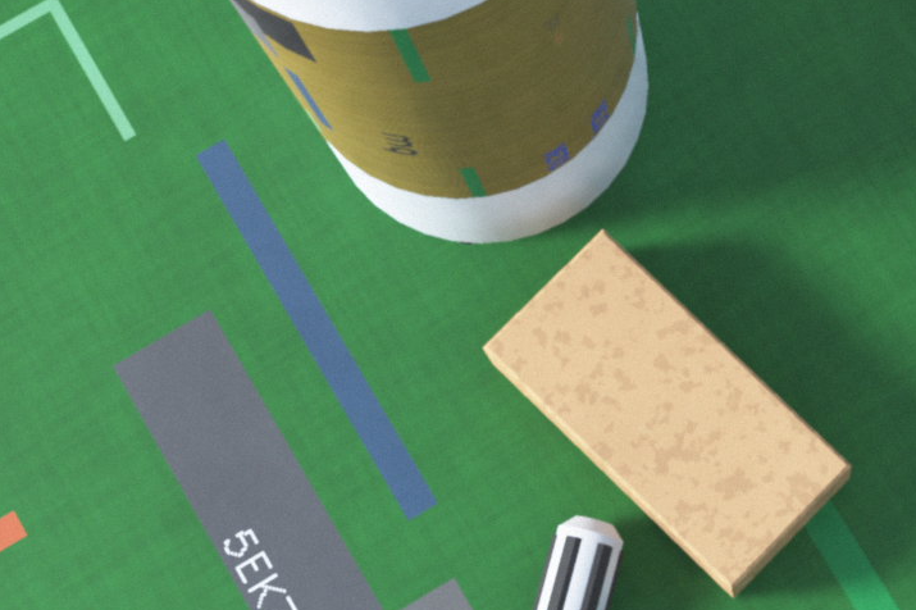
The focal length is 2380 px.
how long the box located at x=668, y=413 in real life approximately 8 cm
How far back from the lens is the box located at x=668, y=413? approximately 52 cm
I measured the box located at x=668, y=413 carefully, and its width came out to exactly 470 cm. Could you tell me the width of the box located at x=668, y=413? About 4 cm, going by the photo. Is 470 cm a typo?
